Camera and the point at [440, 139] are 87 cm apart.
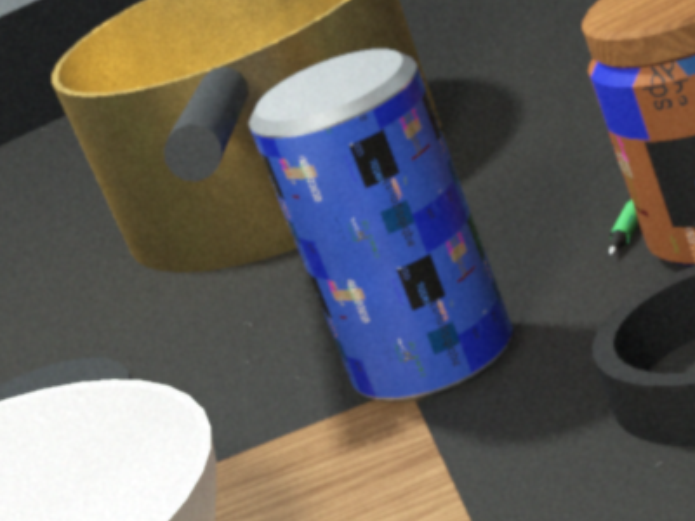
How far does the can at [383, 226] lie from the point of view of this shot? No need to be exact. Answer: 85 cm.
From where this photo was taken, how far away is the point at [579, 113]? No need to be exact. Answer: The camera is 110 cm from the point at [579, 113].
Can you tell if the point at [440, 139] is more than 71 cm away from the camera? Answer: yes
